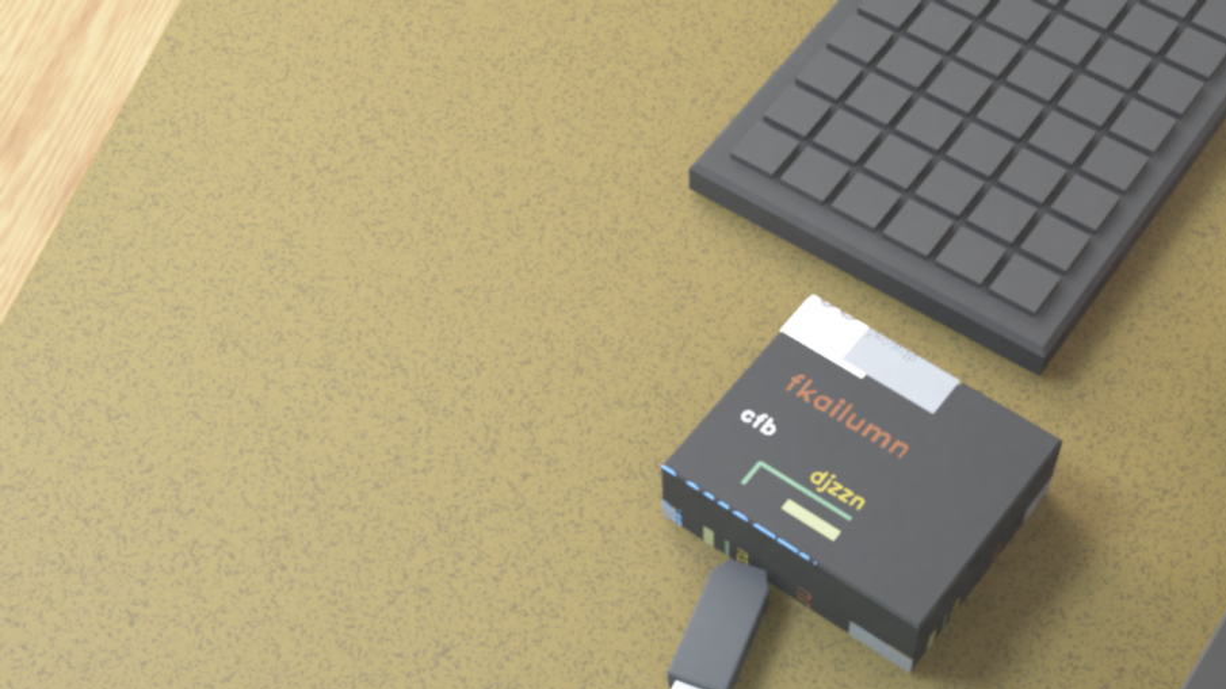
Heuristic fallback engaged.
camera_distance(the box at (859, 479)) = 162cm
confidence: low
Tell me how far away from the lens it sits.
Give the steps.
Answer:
Actual size ~ 9.0 cm
Opposite edges: (728, 390), (993, 561)
Apparent size = sqrt((993 - 728)**2 + (561 - 390)**2) = 315 px
Focal length ~ 1930 px
Depth = focal length * actual size / apparent size = 1930 * 9.0 / 315 = 55.1 cm
